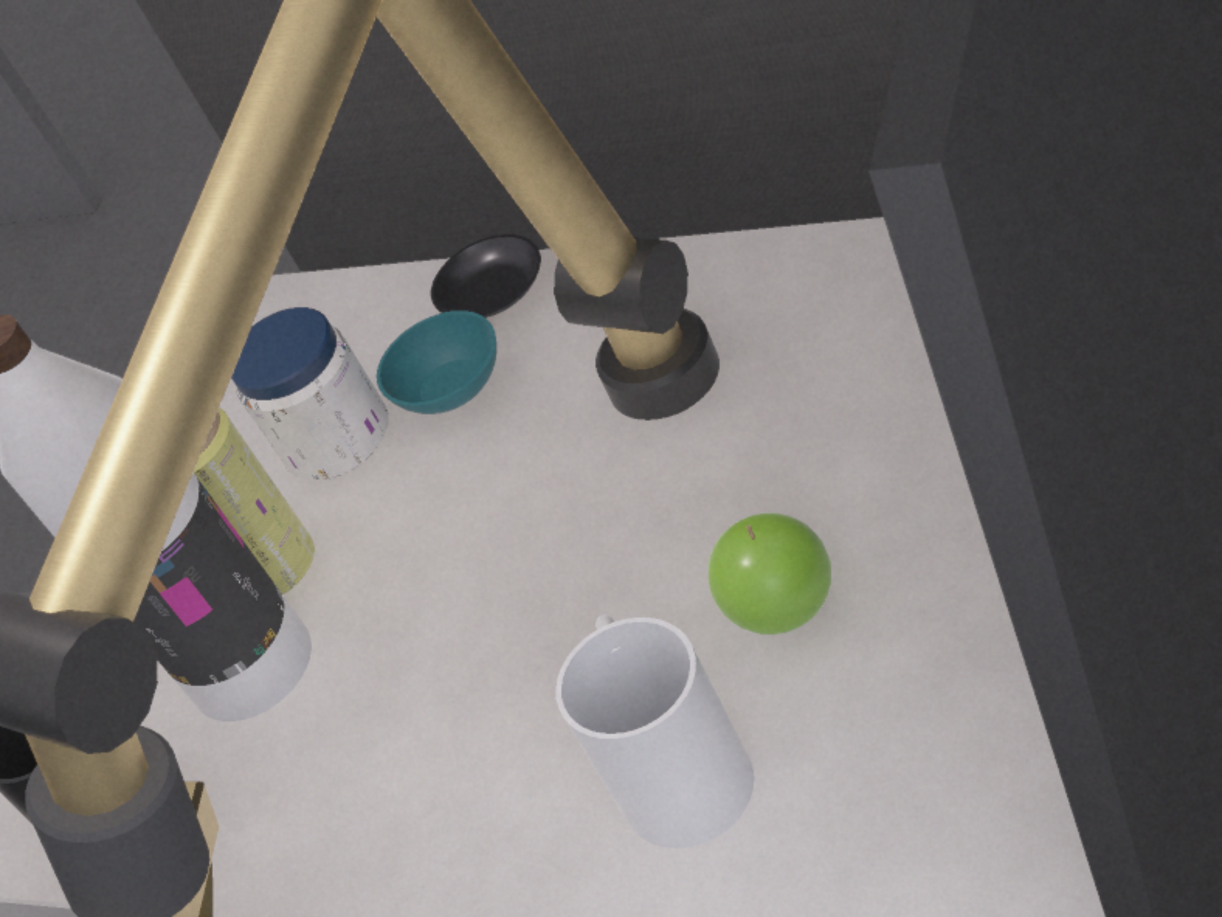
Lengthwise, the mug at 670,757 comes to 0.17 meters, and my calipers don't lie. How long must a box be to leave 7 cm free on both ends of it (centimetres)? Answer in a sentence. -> Going by the figure you gave, it's 31 cm.
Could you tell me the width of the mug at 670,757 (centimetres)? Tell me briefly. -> 9.8 cm
